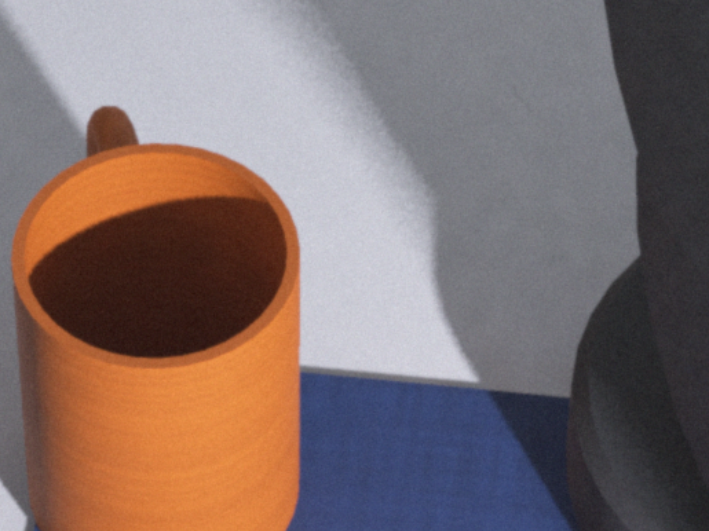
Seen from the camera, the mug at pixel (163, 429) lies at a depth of 105.2 cm.
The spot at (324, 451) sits 113.2 cm from the camera.
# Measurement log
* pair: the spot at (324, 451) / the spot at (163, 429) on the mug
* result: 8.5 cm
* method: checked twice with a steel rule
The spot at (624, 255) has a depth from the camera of 113.7 cm.
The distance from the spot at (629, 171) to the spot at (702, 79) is 22.5 cm.
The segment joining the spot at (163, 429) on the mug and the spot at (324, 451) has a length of 8.5 cm.
